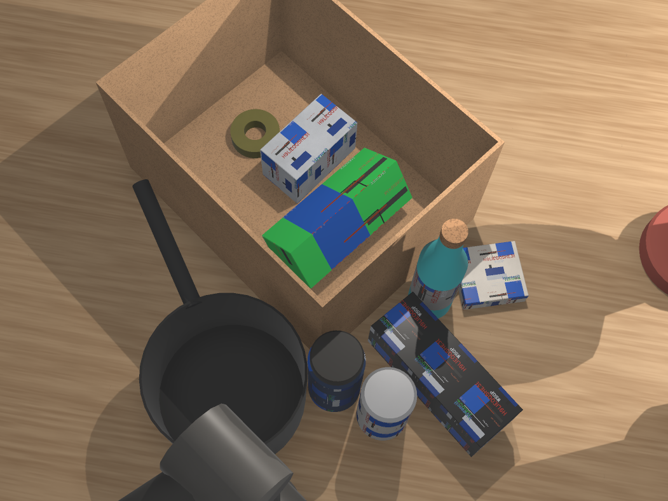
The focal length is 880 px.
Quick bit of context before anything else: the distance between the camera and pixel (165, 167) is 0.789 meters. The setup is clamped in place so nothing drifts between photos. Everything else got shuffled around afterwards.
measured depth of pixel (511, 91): 0.964 meters
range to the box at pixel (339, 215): 0.829 meters
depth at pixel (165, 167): 0.789 meters
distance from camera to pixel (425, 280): 0.778 meters
